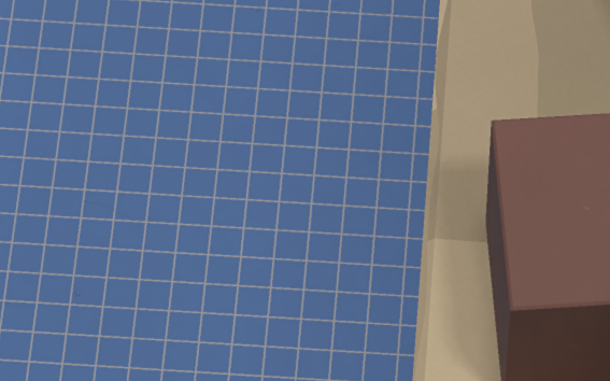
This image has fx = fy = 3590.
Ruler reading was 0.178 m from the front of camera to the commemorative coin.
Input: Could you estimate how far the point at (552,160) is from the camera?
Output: about 0.556 m
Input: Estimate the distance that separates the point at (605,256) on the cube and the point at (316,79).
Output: about 1.044 m
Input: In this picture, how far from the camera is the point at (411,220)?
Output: about 1.553 m
